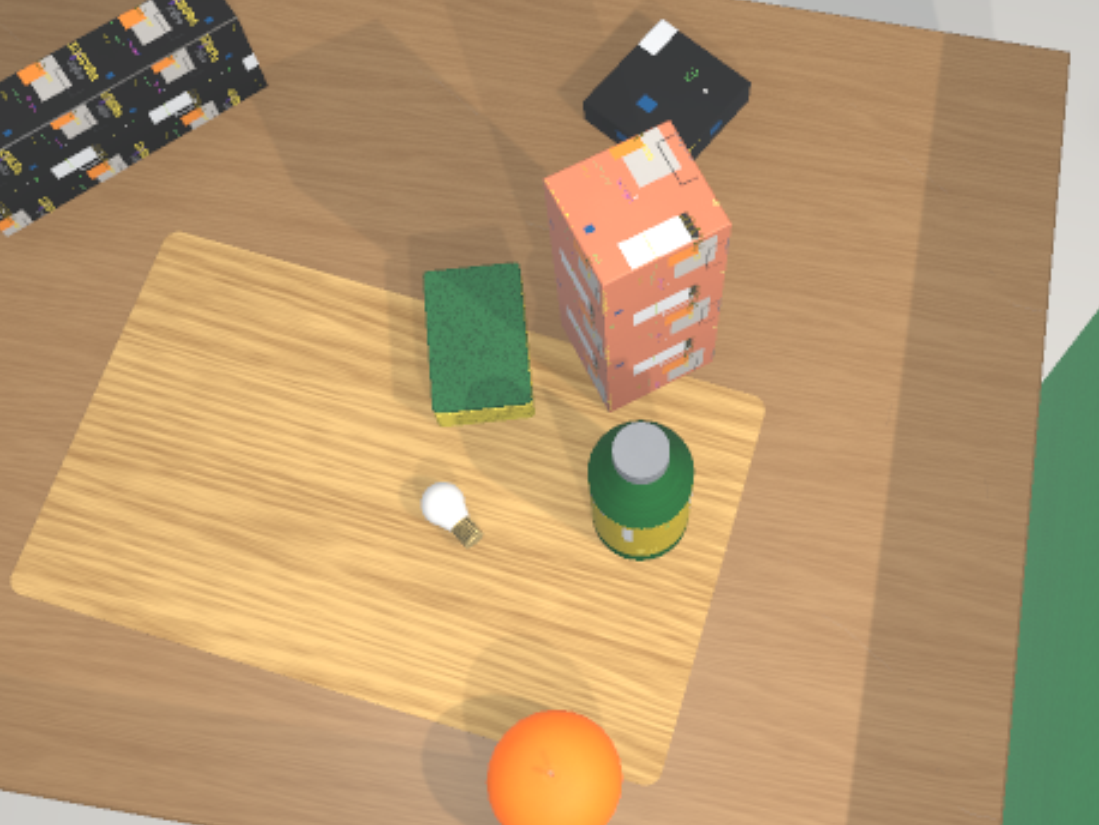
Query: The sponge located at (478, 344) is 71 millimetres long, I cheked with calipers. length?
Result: 71 millimetres.
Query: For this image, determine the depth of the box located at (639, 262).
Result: 558 millimetres.
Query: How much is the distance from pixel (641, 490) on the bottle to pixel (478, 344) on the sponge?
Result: 125 millimetres.
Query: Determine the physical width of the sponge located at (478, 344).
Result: 44 millimetres.
